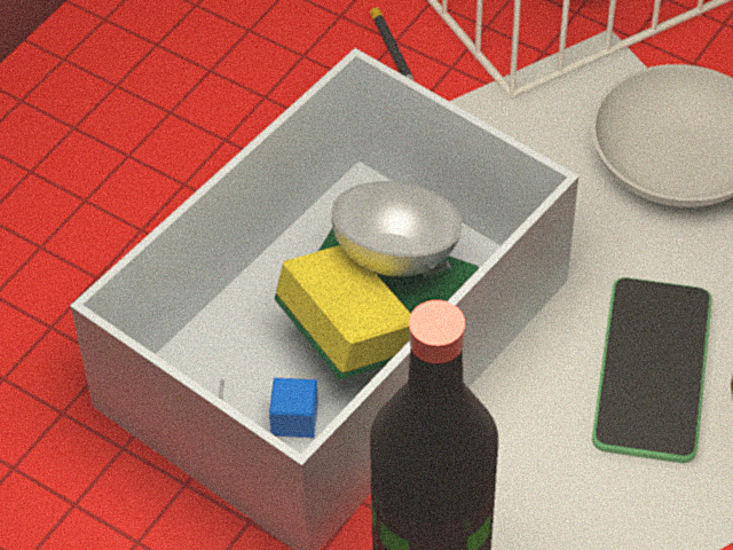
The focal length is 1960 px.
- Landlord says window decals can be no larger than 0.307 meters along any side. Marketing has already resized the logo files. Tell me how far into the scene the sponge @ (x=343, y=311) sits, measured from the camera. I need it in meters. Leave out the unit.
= 1.336
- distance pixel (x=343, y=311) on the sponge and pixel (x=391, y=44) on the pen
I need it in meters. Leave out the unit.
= 0.337
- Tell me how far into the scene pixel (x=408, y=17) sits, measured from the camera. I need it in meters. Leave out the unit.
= 1.625
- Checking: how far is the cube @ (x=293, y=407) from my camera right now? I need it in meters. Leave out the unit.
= 1.349
